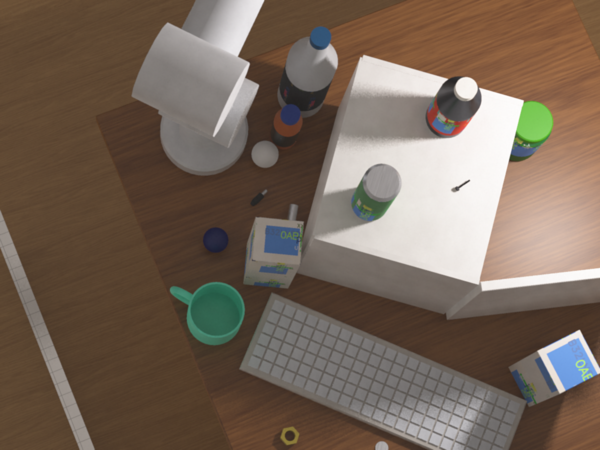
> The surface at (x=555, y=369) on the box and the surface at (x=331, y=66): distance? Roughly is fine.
0.6 m.
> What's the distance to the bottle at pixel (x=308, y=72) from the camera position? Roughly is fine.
2.5 m.
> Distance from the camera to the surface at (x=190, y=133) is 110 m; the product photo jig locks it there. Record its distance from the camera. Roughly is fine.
About 2.5 m, going by the photo. Is 110 m a typo?
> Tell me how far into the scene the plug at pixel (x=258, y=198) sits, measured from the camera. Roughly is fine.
2.6 m.
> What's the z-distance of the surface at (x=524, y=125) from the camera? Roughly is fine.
2.6 m.
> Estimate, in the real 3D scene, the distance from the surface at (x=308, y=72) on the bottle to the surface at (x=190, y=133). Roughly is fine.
0.2 m.
